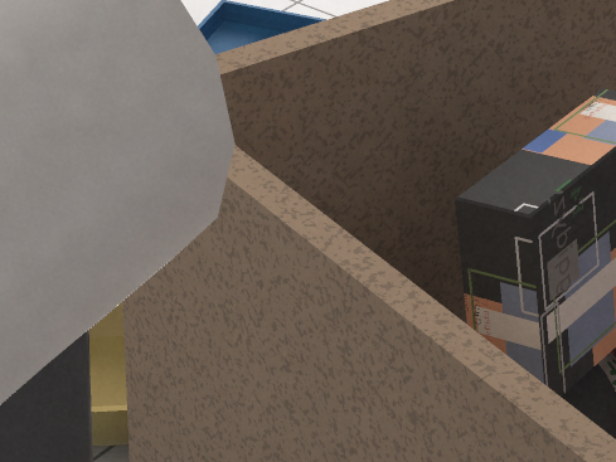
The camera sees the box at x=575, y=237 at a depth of 76.1 cm.
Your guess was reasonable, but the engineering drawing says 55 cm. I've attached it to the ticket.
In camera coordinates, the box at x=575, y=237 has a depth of 55 cm.
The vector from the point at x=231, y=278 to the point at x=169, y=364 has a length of 4.7 cm.
